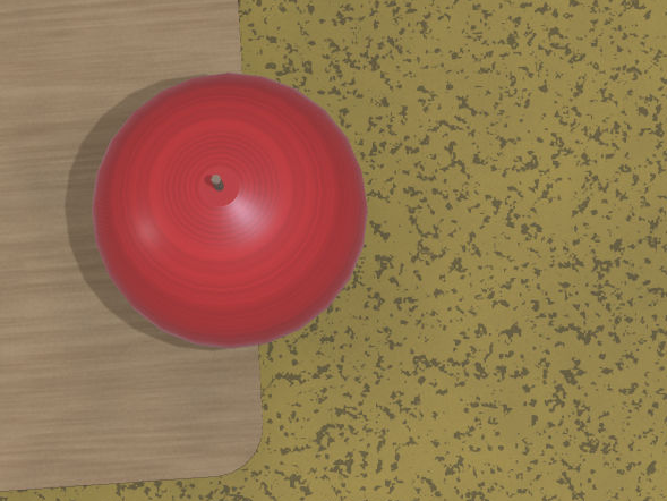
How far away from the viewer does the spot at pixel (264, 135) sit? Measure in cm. 106.1 centimetres.
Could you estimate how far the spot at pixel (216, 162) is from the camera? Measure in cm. 105.7 centimetres.
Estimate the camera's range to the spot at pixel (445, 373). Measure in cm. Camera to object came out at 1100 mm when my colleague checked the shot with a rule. 110 centimetres.
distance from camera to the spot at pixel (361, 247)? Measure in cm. 107.3 centimetres.
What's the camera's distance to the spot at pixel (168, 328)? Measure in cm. 106.5 centimetres.
